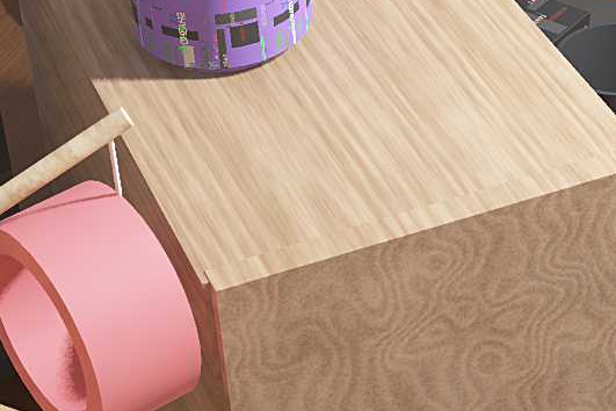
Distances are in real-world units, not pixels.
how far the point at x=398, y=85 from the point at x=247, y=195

10.4 cm

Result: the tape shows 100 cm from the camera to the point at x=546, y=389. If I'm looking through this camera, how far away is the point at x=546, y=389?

100 cm

